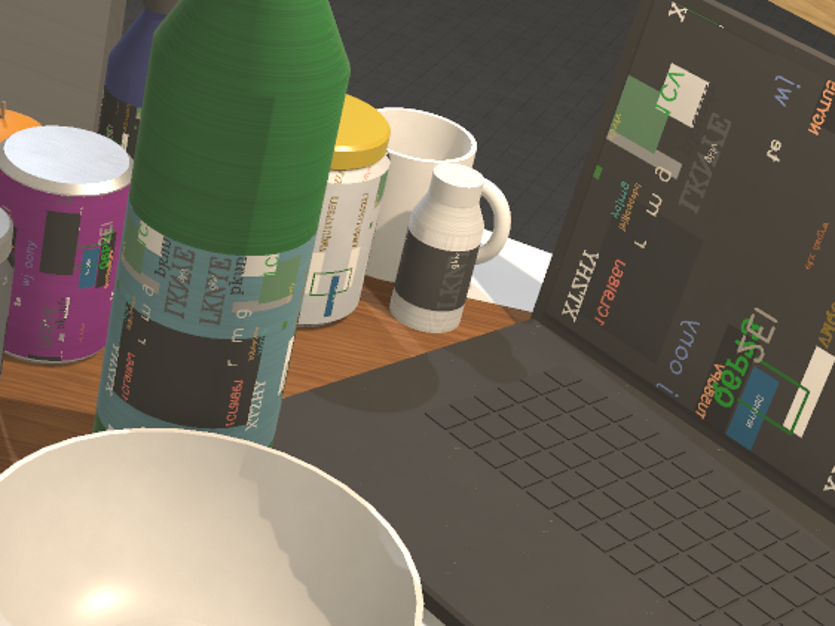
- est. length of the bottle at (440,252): 3.9 inches.
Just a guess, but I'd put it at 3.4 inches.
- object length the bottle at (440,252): 3.9 inches.
